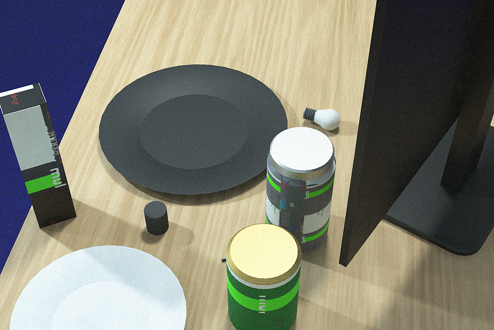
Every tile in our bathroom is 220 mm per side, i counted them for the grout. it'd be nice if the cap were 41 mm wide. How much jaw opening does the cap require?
26 mm
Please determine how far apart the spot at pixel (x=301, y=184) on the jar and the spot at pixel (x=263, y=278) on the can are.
117 mm
